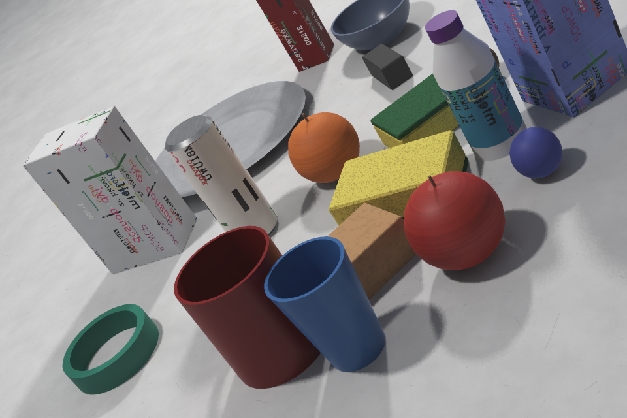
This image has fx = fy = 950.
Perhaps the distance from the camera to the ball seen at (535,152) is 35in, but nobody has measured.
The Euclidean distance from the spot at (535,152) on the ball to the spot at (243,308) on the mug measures 10.6in.
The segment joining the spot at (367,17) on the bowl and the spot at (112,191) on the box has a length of 16.8in.
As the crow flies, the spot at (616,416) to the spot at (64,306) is 26in.
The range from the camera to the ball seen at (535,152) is 30.2in.
